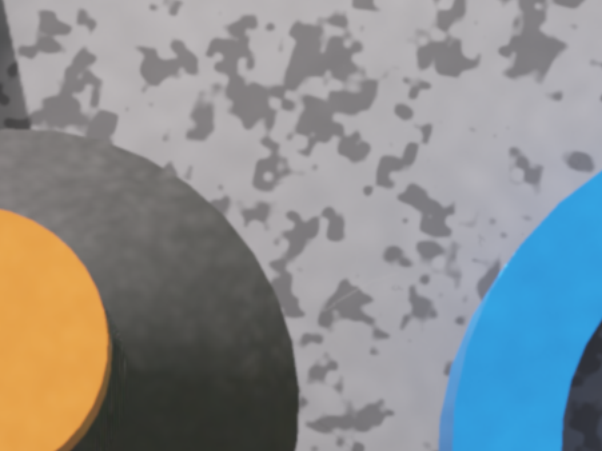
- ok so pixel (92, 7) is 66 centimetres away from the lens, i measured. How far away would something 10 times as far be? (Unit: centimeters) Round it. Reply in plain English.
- It works out to 660 centimetres.
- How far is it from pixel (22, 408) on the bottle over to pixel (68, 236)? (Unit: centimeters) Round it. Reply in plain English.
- 7 centimetres
